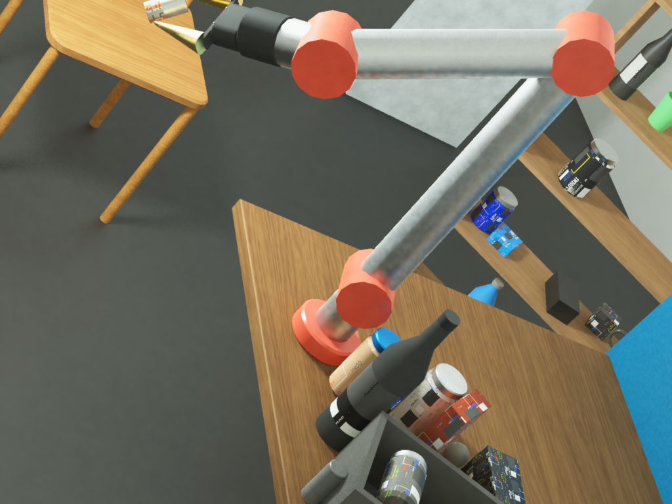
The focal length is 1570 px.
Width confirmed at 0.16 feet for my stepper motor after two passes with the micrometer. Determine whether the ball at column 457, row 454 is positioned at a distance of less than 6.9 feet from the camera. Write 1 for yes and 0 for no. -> 0
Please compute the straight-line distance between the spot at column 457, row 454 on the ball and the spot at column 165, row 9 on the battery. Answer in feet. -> About 2.9 feet.
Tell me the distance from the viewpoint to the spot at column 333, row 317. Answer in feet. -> About 8.5 feet.
